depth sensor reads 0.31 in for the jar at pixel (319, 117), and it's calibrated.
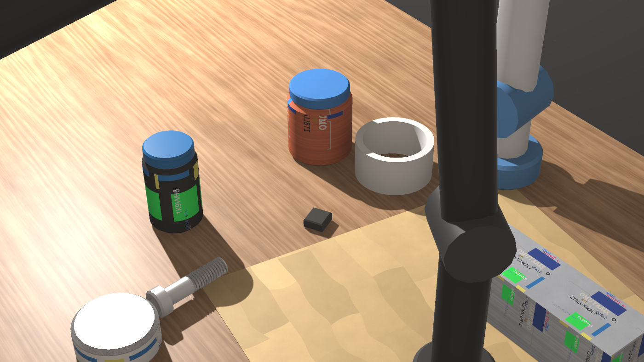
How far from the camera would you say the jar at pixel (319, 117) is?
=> It looks closer to 47.3 in, so I'd double-check that 0.31 in.
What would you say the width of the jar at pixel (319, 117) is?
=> About 3 in.
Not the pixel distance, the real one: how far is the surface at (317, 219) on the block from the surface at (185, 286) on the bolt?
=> About 7.1 in.
